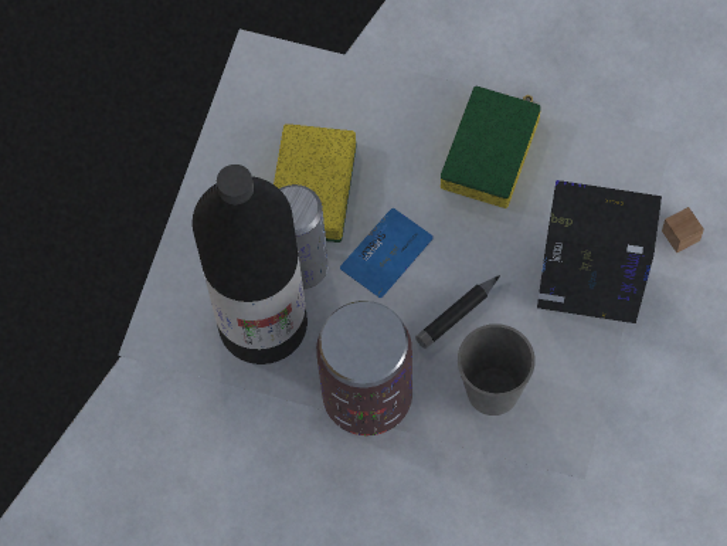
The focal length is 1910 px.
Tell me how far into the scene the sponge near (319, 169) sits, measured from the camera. ~1.91 m.
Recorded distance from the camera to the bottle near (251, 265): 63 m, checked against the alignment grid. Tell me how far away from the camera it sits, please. It looks closer to 1.65 m, so I'd double-check that 63 m.
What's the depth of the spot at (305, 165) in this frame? ~1.92 m.
